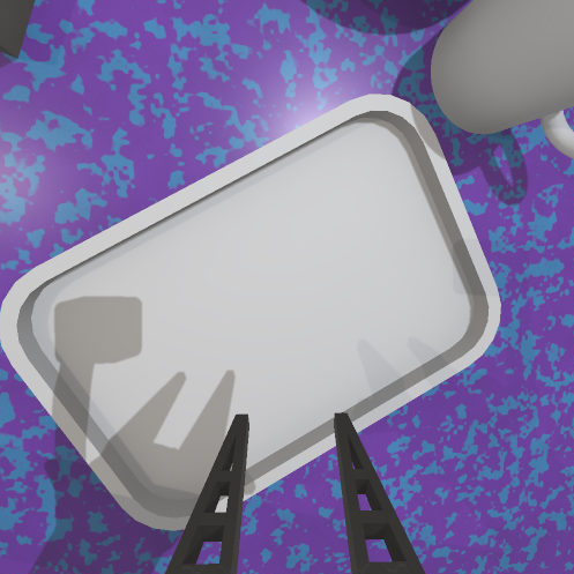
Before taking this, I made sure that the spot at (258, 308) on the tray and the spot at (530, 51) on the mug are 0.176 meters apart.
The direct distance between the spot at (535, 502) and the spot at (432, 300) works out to 0.189 meters.
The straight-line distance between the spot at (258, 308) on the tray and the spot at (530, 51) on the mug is 0.176 meters.
